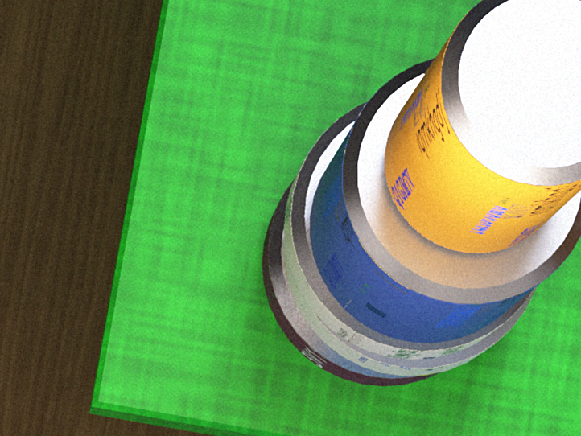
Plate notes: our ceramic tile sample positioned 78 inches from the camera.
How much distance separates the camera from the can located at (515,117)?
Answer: 35.4 inches
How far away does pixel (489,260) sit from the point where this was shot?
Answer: 40.5 inches
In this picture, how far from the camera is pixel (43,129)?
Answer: 78.6 inches
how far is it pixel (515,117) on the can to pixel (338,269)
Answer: 8 inches
